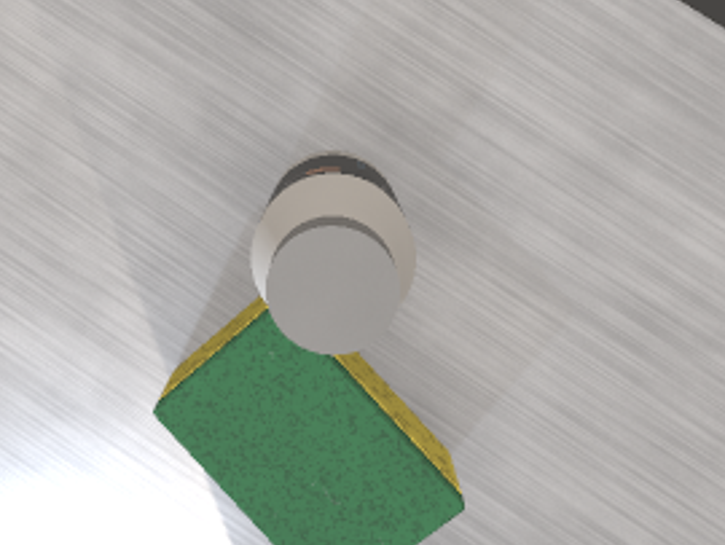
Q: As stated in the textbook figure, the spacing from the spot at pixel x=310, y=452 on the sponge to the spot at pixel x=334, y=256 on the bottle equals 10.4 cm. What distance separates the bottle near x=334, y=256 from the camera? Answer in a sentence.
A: The depth is 19.5 cm.
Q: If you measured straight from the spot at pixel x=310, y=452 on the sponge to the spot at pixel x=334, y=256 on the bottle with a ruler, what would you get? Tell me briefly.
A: 10.4 cm
